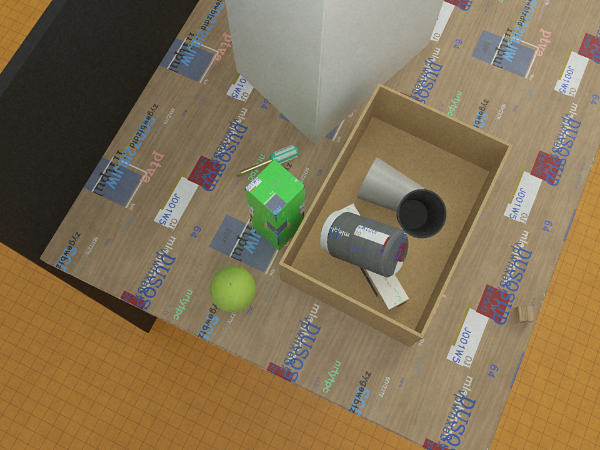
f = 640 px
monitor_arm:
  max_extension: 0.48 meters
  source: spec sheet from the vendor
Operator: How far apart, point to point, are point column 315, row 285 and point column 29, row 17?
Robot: 1.929 meters
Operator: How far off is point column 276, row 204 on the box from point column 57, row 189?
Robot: 0.417 meters
